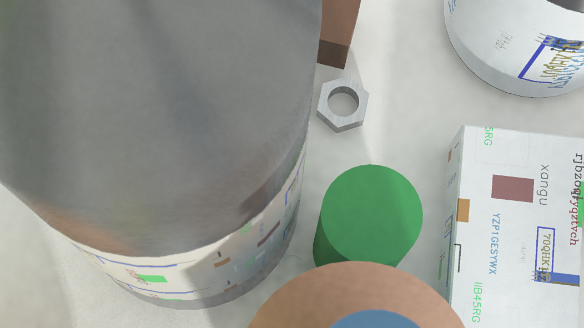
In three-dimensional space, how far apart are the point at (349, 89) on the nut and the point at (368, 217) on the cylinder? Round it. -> About 0.1 m
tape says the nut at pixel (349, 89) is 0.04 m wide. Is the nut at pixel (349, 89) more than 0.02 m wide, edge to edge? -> Yep
